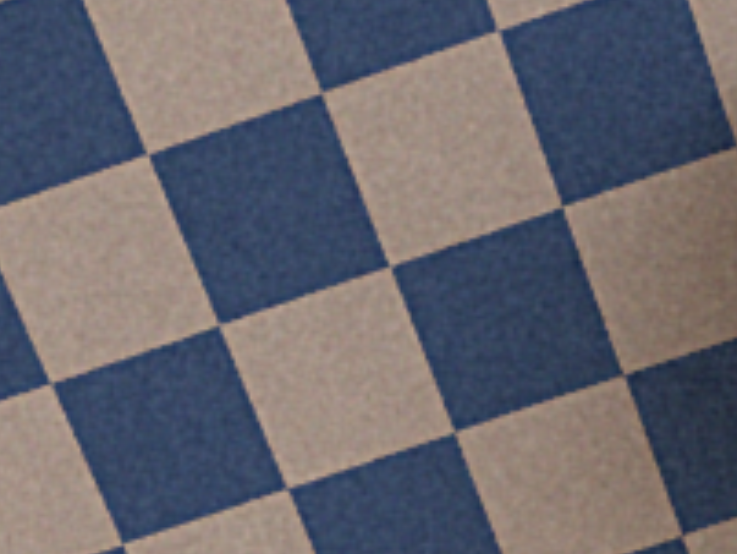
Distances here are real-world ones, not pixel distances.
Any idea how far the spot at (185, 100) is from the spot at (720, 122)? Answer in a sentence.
The segment joining the spot at (185, 100) and the spot at (720, 122) has a length of 2 inches.
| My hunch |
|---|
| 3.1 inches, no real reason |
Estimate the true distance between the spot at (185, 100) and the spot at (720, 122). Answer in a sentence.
Going straight from the spot at (185, 100) to the spot at (720, 122) covers 2 inches.
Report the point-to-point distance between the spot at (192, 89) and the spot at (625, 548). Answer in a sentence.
Between the spot at (192, 89) and the spot at (625, 548), the distance is 2.4 inches.
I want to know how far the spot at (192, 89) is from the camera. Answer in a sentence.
The camera sees the spot at (192, 89) at a depth of 5.9 inches.
